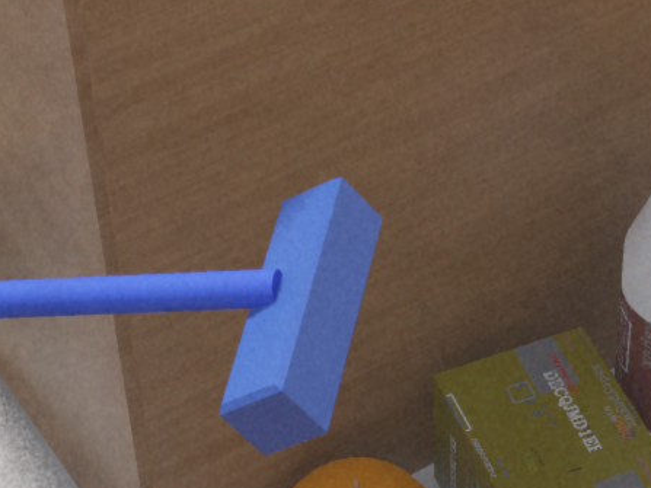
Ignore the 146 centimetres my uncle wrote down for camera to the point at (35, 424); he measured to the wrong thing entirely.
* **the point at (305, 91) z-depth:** 92 centimetres
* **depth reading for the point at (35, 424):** 116 centimetres
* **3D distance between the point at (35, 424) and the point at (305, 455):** 16 centimetres
